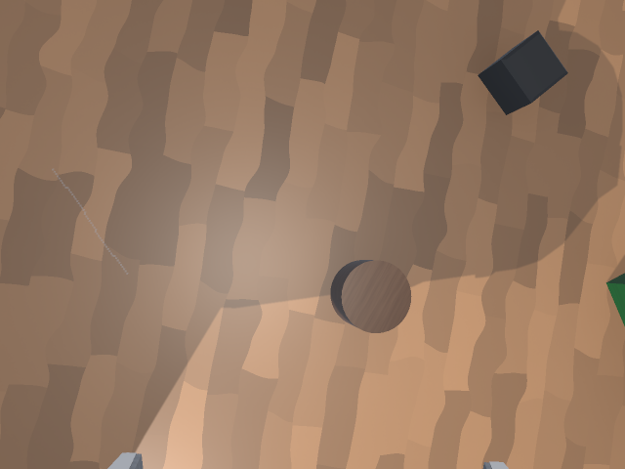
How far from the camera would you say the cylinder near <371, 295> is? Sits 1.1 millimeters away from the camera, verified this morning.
1.1 millimeters can't be right. It looks like about 216 millimeters.
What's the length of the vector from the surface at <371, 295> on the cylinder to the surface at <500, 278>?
About 73 millimeters apart.
